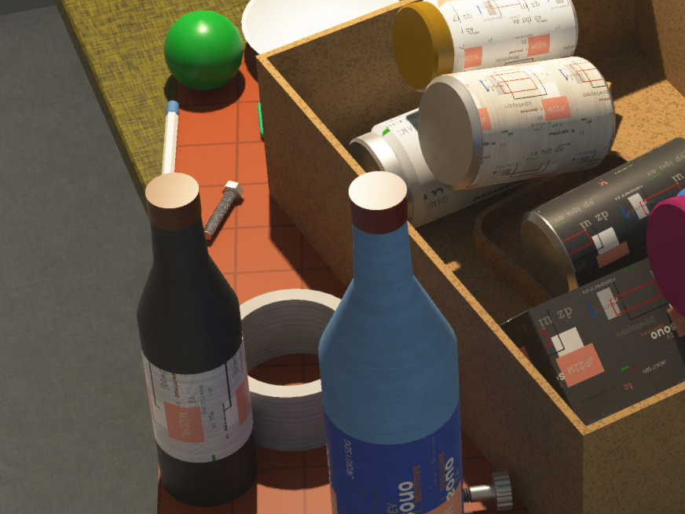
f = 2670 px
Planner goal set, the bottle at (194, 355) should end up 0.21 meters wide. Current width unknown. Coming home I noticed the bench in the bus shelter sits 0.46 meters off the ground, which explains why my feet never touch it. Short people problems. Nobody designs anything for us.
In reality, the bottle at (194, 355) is 0.06 meters wide.
